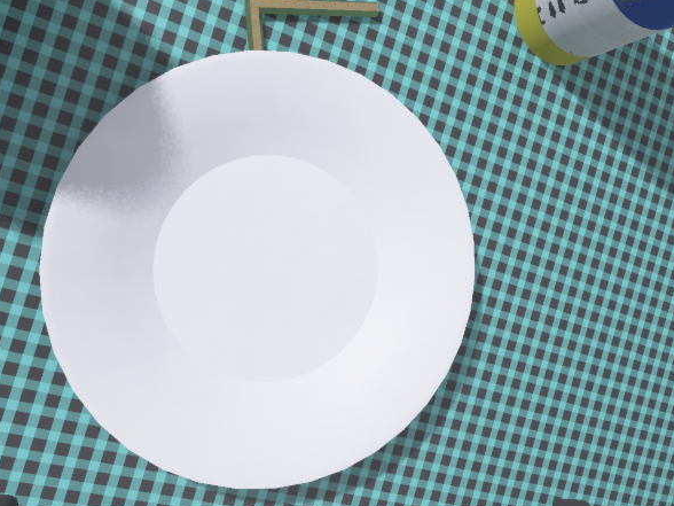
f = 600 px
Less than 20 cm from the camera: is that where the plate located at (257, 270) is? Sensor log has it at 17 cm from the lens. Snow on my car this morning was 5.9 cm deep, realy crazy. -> yes
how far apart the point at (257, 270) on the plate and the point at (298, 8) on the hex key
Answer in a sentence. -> The distance from the point at (257, 270) on the plate to the point at (298, 8) on the hex key is 7 cm.
